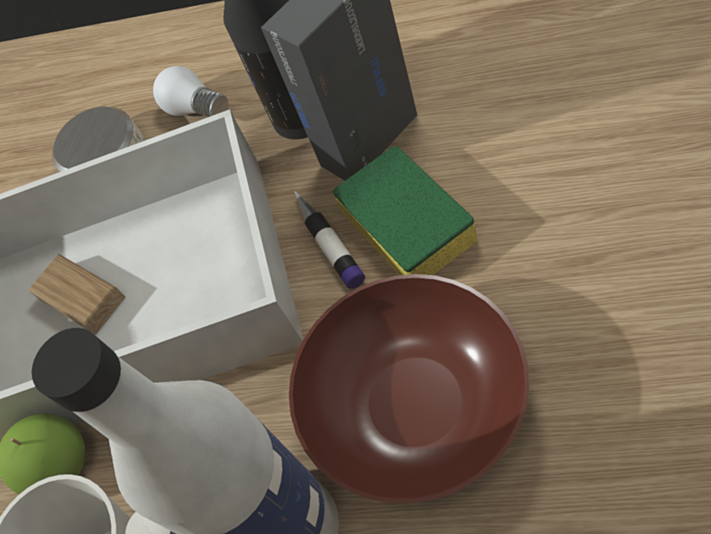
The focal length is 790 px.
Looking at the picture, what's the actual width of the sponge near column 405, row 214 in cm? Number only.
7.4
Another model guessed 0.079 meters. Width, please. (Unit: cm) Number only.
7.4
